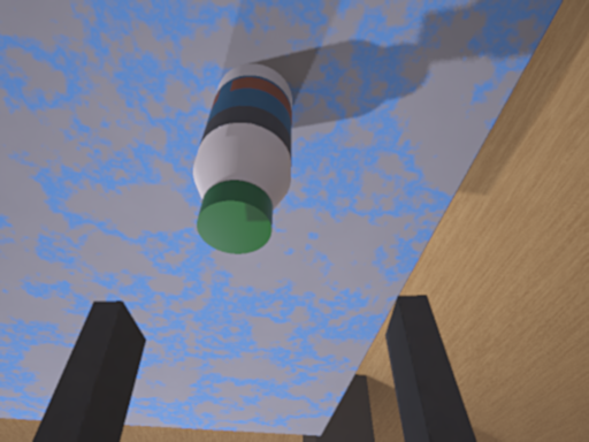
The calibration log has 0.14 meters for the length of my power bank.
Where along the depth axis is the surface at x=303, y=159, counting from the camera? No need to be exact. Approx. 0.27 meters.
